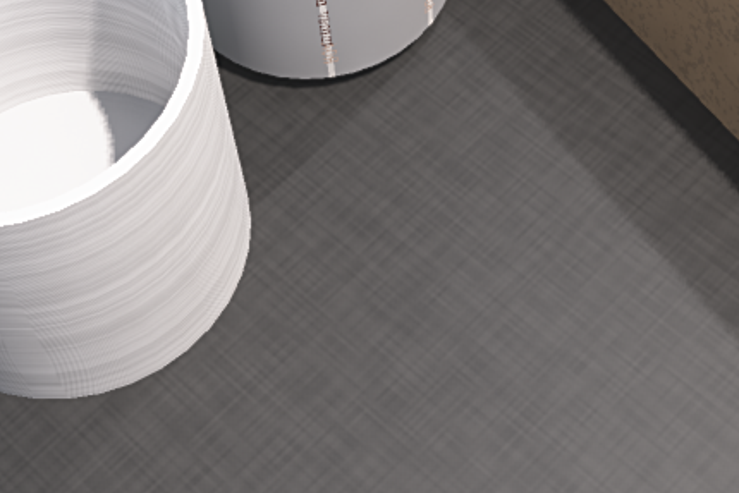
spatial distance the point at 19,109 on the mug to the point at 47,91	0.3 inches.
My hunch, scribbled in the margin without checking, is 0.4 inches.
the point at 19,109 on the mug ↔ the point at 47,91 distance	0.3 inches.
